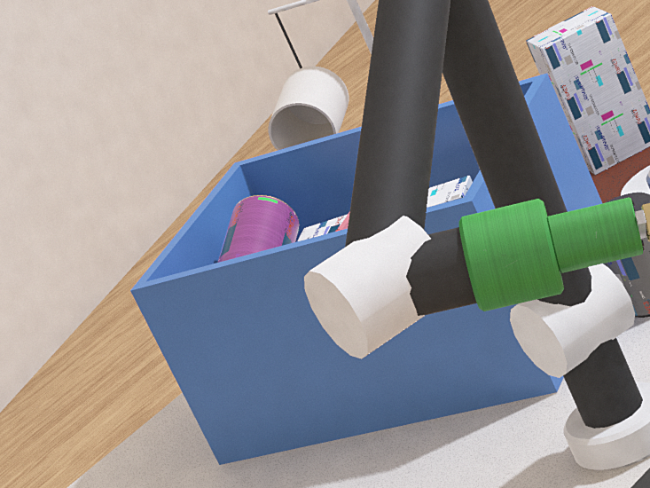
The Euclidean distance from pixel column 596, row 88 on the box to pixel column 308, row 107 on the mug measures 1.2 ft.
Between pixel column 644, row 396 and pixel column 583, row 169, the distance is 1.4 ft.
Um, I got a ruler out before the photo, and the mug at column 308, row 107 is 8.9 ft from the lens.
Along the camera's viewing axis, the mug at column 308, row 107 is 8.9 ft out.
